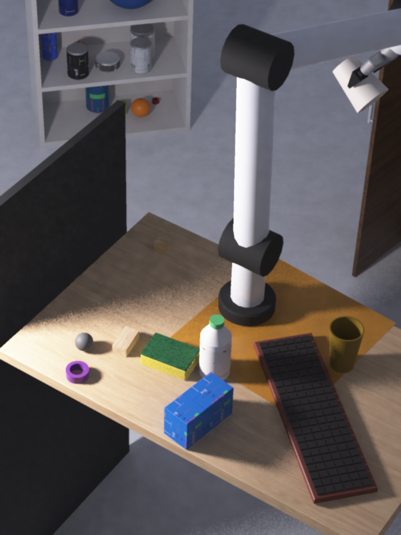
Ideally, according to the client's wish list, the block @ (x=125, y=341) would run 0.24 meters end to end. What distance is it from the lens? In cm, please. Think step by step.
Real span ≈ 6.7 cm
Opposite edges: (117, 354), (134, 329)
Span in pixels = √((134 − 117)² + (354 − 329)²) = 30 px
Focal length ≈ 1430 px
Distance from the camera = focal length × real span ÷ span in pixels = 1430 × 6.7 ÷ 30 = 319.4 cm
